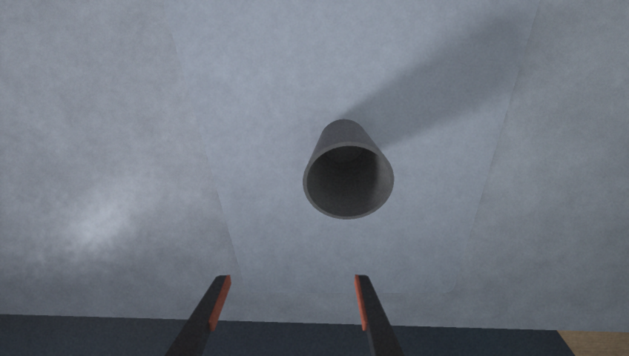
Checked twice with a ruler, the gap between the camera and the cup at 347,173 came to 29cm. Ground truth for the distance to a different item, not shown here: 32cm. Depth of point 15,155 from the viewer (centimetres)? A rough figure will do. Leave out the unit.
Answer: 33
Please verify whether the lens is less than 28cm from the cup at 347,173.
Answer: No.
